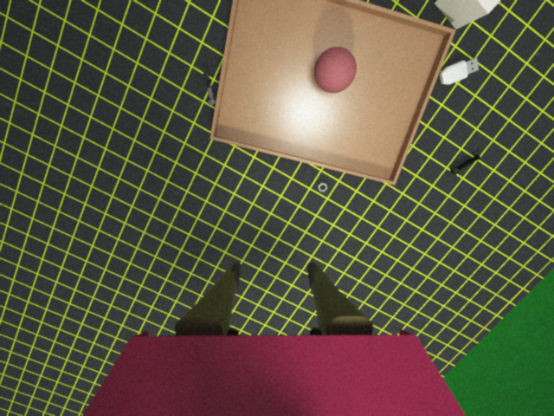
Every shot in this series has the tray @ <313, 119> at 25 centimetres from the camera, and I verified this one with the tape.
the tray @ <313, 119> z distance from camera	25 centimetres.
